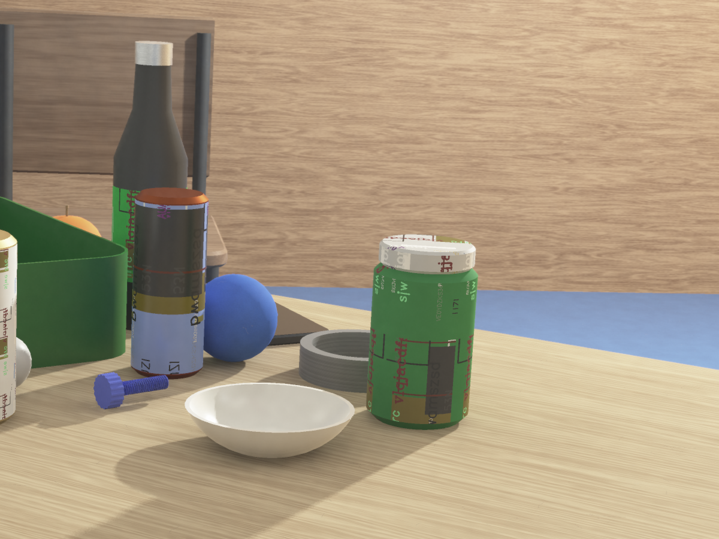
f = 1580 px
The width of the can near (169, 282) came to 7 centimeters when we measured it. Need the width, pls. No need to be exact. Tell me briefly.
7 centimeters
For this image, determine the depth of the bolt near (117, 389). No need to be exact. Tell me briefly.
144 centimeters from the camera.
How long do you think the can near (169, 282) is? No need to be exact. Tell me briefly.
18 centimeters end to end.
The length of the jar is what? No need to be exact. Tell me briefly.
18 centimeters end to end.
